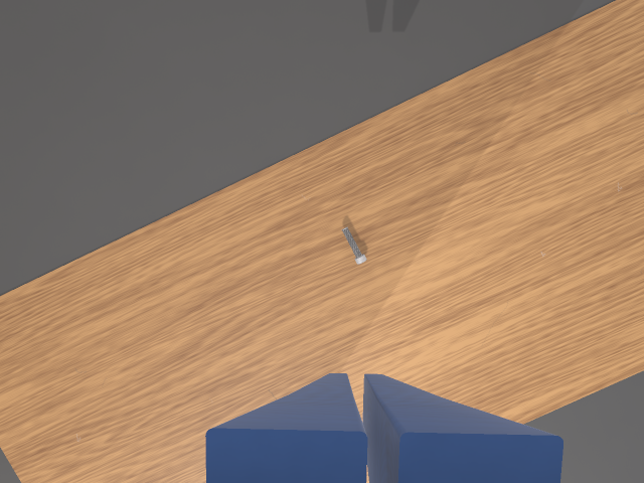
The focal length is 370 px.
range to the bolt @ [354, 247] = 20.7 cm.
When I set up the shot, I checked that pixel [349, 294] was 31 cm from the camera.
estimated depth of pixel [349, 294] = 31 cm.
